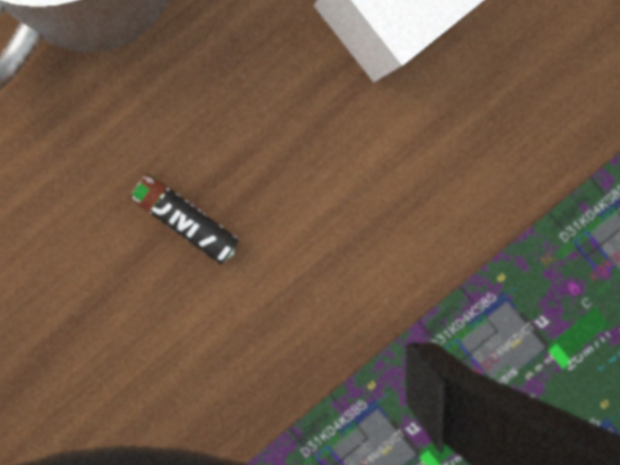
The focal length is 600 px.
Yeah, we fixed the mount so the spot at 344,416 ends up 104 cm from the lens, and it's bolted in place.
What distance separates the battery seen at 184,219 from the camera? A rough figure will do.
About 25 cm.
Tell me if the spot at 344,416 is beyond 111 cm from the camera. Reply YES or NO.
NO.
